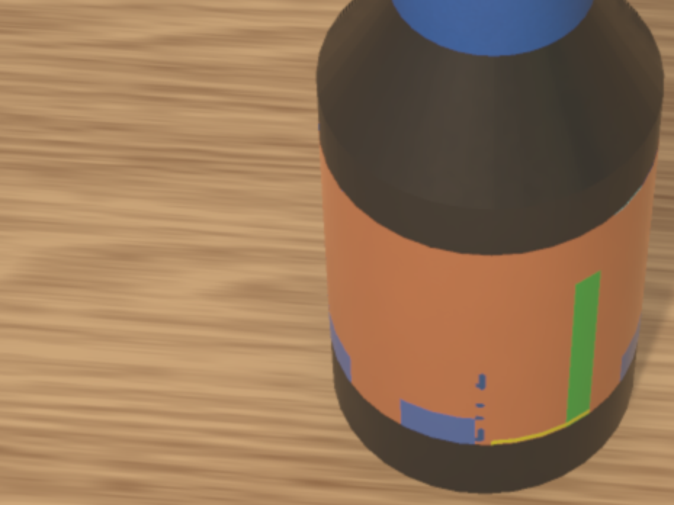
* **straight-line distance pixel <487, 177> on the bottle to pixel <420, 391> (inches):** 2
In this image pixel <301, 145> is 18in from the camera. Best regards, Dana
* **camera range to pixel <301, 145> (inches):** 18
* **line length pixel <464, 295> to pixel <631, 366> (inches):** 2
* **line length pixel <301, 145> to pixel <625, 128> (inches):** 4
